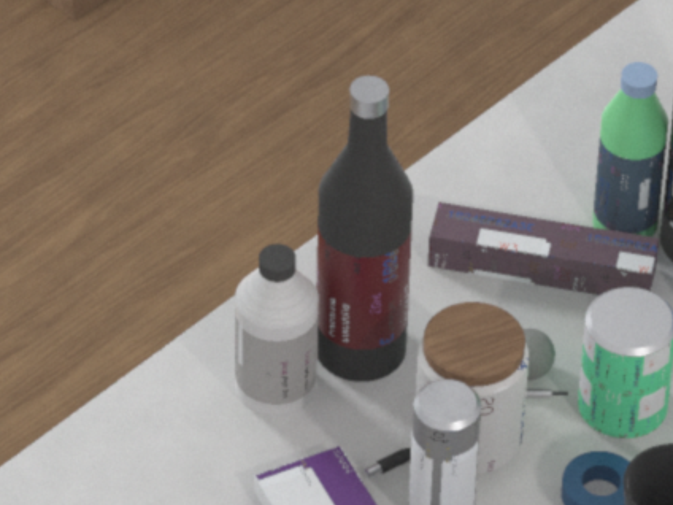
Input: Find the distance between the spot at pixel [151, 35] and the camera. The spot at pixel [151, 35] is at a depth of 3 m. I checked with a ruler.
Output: 3 m.
